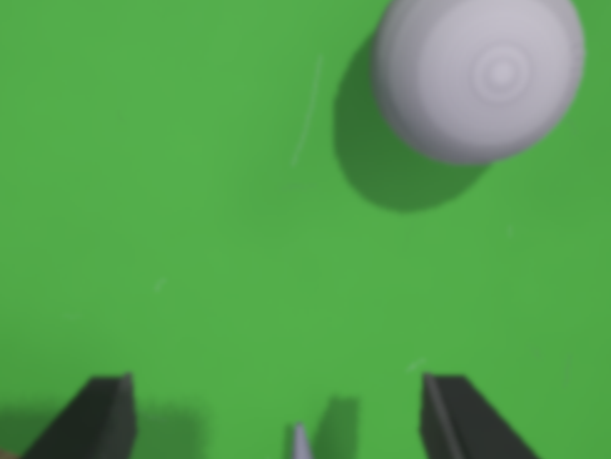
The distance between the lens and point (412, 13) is 135 mm.
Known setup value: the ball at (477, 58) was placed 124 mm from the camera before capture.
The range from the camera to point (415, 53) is 128 mm.
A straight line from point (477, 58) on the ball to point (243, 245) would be 71 mm long.
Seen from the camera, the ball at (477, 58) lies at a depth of 124 mm.
